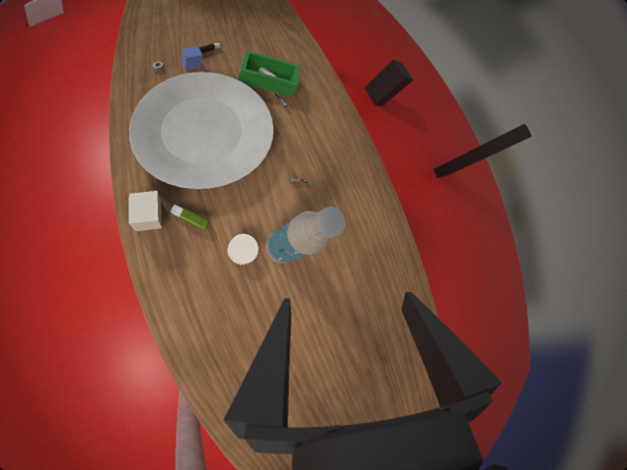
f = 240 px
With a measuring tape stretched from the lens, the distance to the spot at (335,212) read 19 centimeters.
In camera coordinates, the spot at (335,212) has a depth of 19 centimeters.
